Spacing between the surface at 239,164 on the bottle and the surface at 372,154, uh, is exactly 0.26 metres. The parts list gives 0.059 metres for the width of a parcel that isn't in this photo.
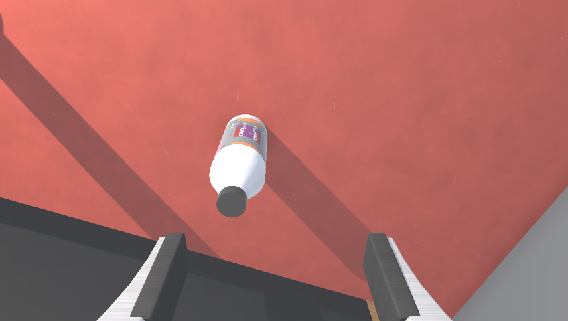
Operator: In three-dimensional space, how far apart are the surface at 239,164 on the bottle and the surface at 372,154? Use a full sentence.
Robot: The vector from the surface at 239,164 on the bottle to the surface at 372,154 has a length of 0.26 metres.
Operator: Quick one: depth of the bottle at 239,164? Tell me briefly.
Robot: The scene depth at the bottle at 239,164 is 0.357 metres.
